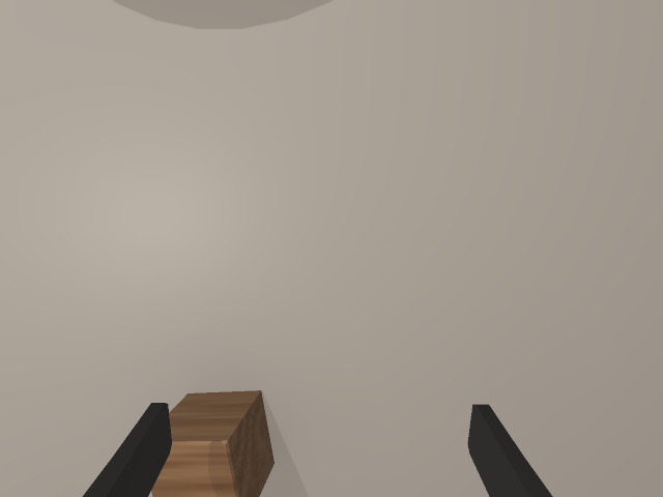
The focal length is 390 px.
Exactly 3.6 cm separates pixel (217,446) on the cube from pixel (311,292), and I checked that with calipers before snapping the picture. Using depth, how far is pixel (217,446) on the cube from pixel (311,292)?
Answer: 3.6 cm
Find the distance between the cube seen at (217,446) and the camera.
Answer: 7.7 cm
